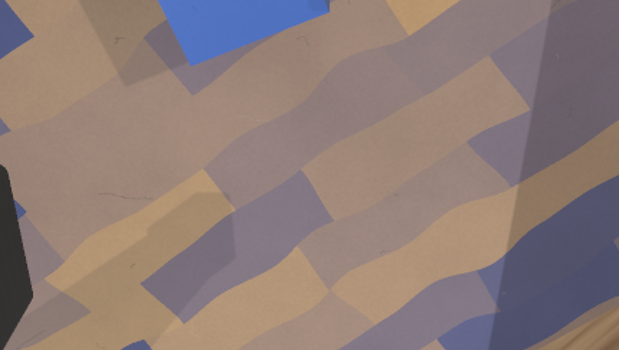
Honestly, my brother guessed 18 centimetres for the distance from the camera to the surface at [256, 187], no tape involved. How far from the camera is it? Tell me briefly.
The depth of the surface at [256, 187] is 22.4 centimetres.
